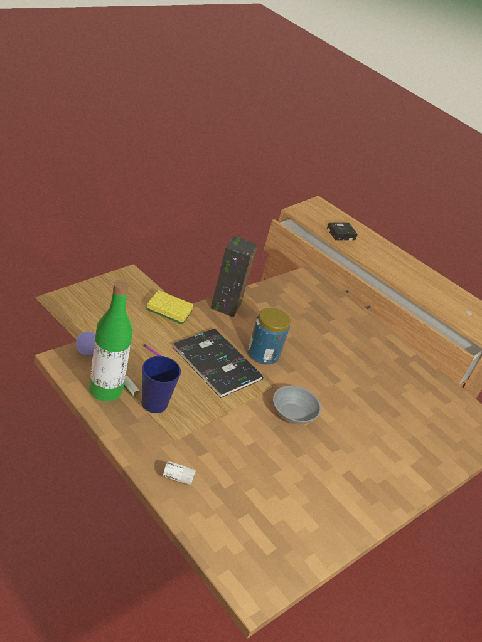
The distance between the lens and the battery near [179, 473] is 1.49 meters.
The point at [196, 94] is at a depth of 5.2 meters.
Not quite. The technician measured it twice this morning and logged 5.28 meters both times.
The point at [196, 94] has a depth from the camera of 5.28 meters.
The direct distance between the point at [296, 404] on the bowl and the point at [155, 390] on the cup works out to 0.37 meters.
